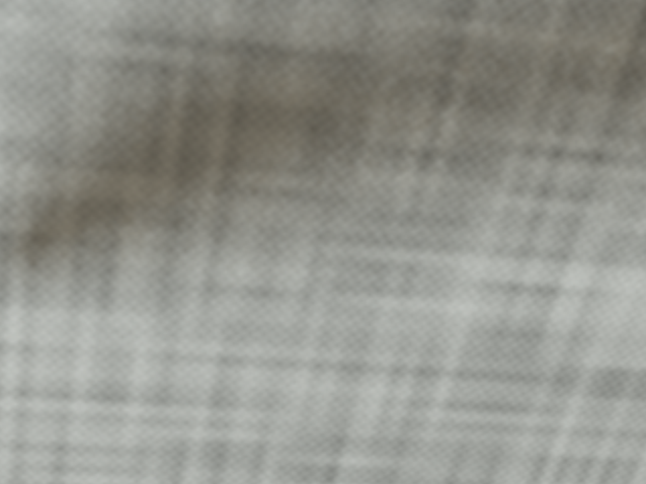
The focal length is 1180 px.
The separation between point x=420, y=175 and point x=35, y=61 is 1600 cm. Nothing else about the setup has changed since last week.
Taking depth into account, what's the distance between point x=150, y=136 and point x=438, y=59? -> 3.8 cm
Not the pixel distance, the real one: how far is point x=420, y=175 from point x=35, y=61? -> It looks closer to 5.2 cm, so I'd double-check that 1600 cm.
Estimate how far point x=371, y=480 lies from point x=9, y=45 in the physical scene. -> 8.9 cm
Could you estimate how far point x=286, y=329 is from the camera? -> 16.8 cm
